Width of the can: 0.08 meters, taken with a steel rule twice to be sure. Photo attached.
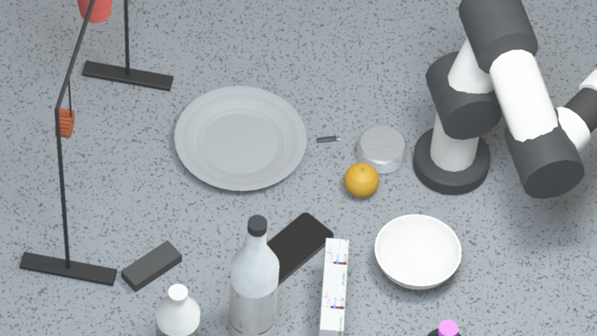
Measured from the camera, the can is 3.36 meters away.
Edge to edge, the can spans 0.08 meters.
